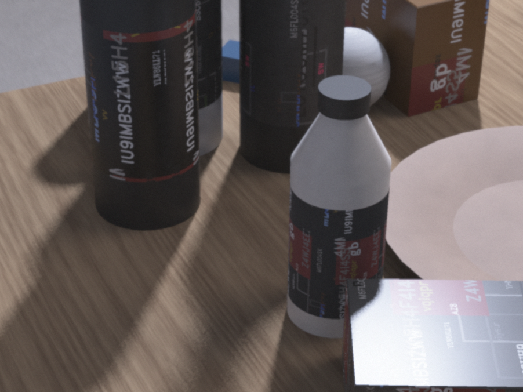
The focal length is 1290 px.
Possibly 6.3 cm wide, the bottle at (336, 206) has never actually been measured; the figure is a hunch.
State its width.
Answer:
about 5.8 cm
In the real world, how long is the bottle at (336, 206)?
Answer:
about 16.5 cm
